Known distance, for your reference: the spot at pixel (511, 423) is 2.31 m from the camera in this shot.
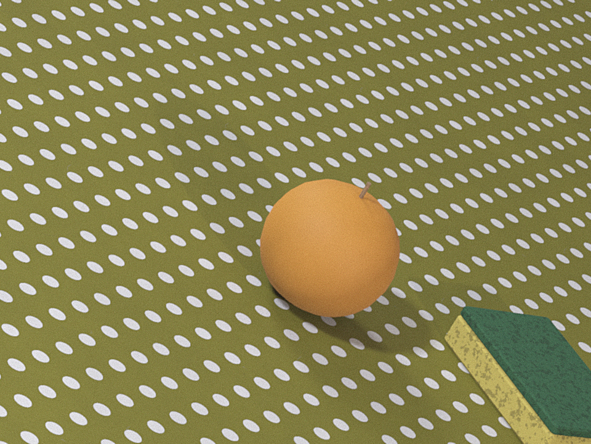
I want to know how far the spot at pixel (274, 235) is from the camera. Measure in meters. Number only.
2.27

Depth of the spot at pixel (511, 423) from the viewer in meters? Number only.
2.31

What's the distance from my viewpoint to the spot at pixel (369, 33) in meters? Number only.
2.82

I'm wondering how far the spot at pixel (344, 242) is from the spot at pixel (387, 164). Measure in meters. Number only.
0.36

